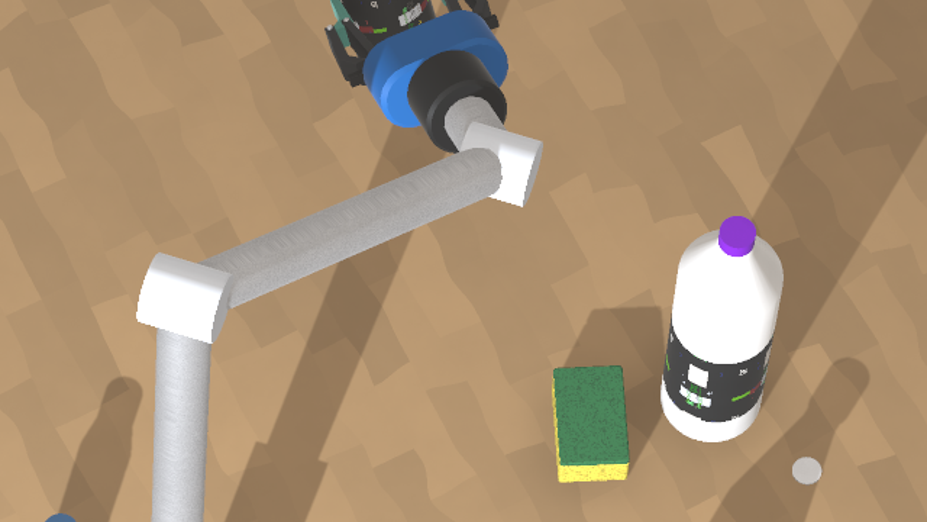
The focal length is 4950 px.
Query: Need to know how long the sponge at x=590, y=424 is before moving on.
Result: 0.1 m
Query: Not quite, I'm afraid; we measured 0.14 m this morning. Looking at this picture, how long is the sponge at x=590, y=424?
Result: 0.14 m
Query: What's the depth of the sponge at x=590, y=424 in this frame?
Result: 5.96 m
